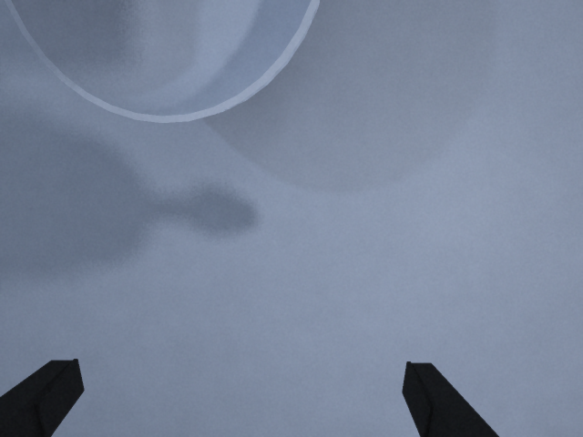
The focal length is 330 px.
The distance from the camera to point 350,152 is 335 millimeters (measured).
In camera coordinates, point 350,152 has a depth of 335 millimeters.
